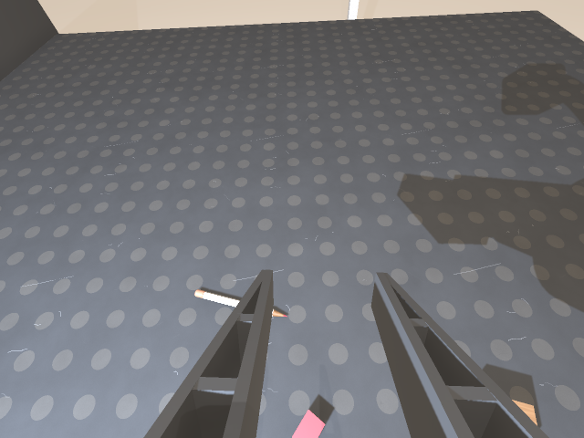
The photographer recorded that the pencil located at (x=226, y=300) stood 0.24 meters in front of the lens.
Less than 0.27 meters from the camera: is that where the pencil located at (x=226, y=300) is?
Yes
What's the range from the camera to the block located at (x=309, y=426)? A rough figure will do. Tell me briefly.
Relative to the camera, the block located at (x=309, y=426) sits at a depth of 0.18 meters.
